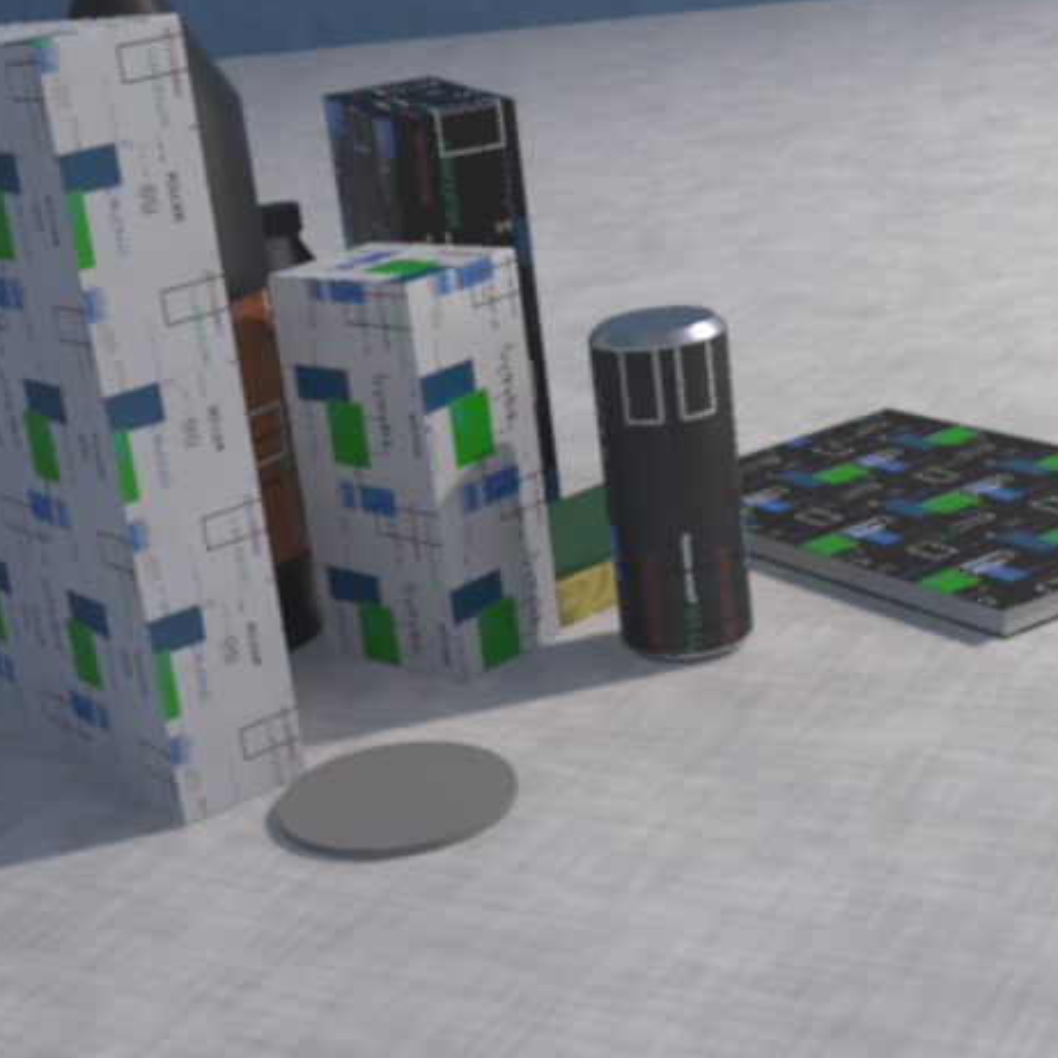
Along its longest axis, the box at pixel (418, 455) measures 0.18 metres.
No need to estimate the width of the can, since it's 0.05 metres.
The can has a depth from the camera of 0.76 metres.
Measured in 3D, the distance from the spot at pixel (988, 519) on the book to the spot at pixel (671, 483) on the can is 0.17 metres.
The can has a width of 0.05 metres.
